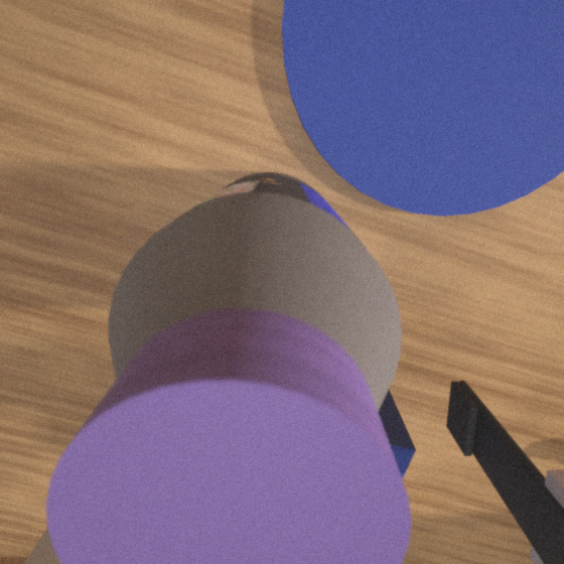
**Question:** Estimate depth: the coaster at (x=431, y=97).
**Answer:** 11.3 cm

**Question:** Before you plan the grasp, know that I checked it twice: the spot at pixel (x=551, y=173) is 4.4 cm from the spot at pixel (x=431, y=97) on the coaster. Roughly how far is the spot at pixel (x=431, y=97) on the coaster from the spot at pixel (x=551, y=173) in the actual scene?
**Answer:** 4.4 cm

